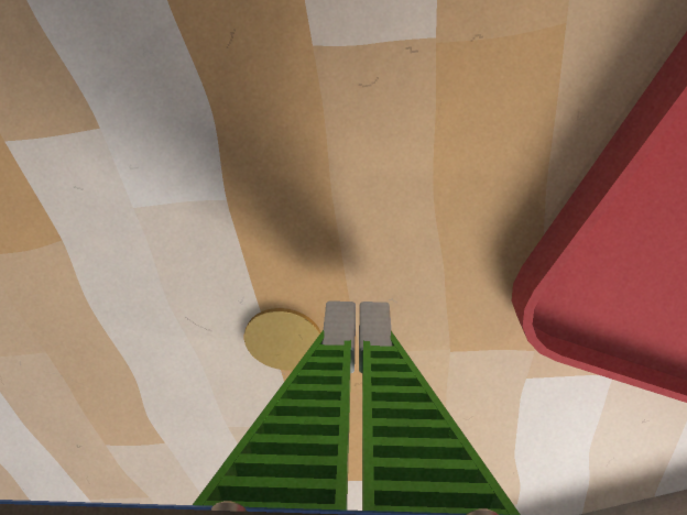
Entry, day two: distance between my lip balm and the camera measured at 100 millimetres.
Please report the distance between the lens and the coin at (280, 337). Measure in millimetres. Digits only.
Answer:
139
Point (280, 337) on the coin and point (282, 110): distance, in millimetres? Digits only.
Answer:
71
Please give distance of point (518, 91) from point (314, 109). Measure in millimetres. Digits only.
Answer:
47
